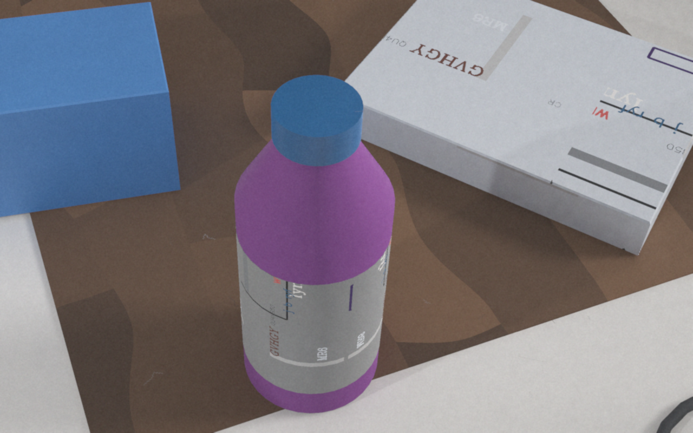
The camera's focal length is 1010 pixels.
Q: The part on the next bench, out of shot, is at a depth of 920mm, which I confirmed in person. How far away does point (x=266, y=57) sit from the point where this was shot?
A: 567mm.
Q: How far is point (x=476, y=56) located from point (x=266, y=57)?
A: 117mm.
